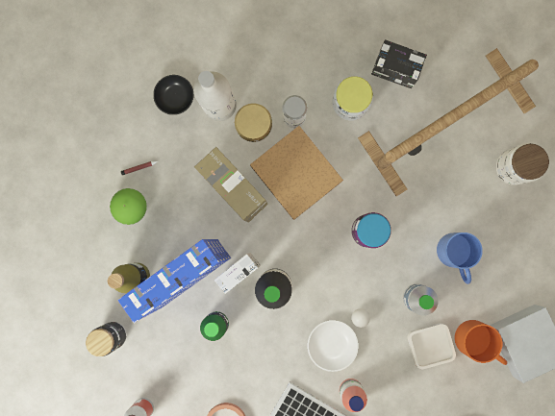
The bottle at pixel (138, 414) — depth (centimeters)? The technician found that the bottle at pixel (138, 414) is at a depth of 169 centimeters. 169
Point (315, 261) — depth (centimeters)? 182
